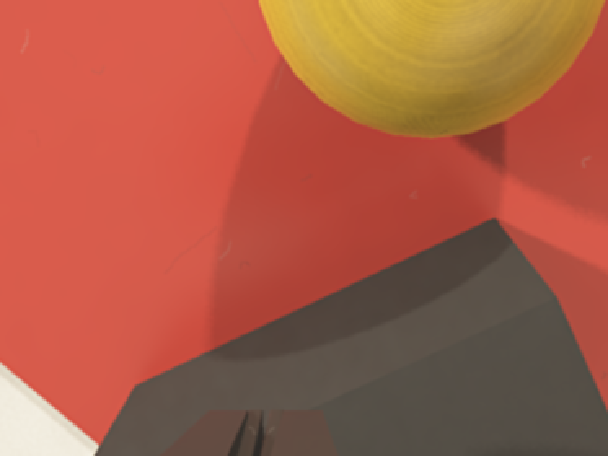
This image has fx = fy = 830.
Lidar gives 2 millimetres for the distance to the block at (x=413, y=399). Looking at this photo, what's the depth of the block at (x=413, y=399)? I think there's been a mix-up: it looks like 125 millimetres, not 2 millimetres.
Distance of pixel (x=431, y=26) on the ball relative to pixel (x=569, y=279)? Around 84 millimetres, point to point.
